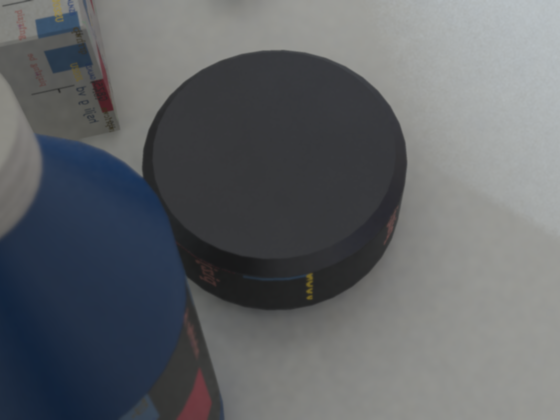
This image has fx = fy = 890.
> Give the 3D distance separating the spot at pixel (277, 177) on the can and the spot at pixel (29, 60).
Close to 88 millimeters.
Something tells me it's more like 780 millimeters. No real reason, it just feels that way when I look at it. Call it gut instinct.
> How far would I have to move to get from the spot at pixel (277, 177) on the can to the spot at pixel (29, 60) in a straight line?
Around 88 millimeters.
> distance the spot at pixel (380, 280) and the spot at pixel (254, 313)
Estimated: 43 millimeters.
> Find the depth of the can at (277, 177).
276 millimeters from the camera.
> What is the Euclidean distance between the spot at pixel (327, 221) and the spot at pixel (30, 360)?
It comes to 130 millimeters.
